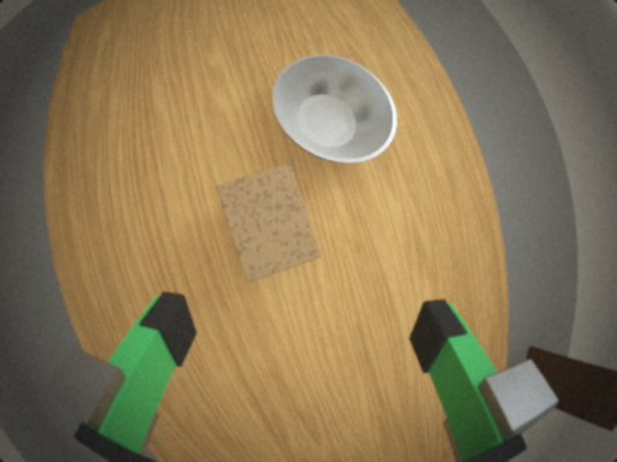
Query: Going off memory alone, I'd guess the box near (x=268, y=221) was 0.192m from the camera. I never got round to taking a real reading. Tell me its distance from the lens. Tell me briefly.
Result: Approximately 0.152m.
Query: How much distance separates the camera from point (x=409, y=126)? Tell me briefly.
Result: 0.259m or so.
